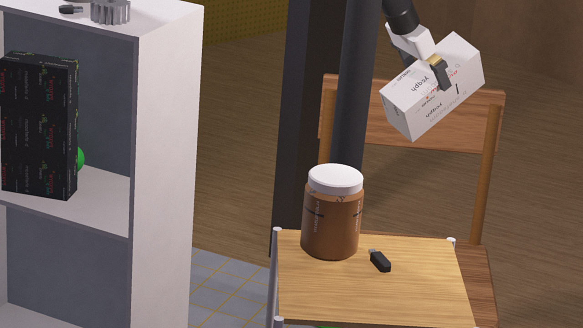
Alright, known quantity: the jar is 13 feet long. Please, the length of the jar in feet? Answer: It looks closer to 0.4 feet, so I'd double-check that 13 feet.
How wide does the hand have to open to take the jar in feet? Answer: 0.2 feet.
